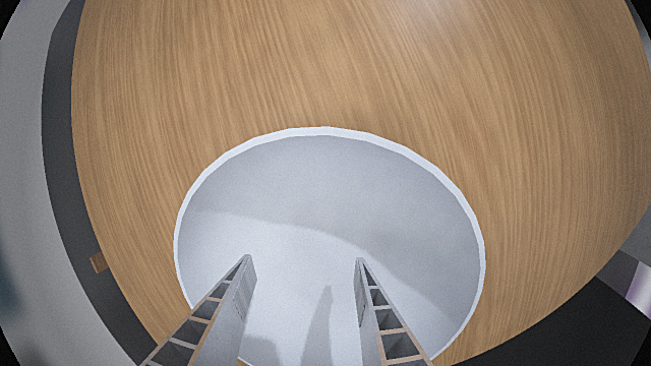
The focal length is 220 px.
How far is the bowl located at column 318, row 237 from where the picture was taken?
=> About 5 inches
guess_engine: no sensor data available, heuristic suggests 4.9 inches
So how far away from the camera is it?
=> About 5 inches
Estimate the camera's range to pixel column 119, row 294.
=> About 55.6 inches
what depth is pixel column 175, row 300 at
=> About 6.4 inches
